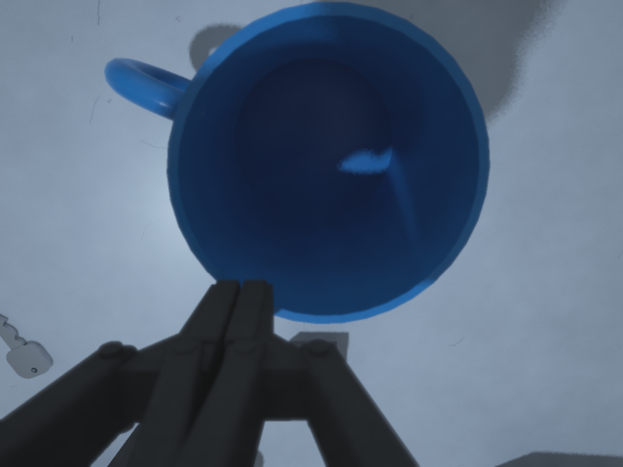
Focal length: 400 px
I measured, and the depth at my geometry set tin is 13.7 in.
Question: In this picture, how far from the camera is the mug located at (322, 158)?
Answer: Approx. 8.5 in.

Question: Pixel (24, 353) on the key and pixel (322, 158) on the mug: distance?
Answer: Approx. 8.7 in.

